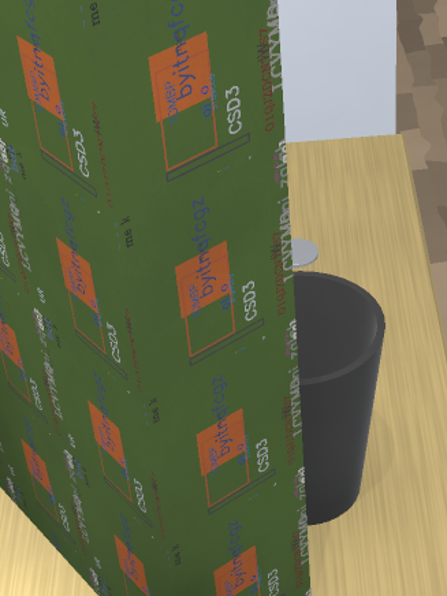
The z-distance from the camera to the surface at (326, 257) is 669 millimeters.
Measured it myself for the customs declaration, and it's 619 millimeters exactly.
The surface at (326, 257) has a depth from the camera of 619 millimeters.
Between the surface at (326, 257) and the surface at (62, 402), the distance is 240 millimeters.
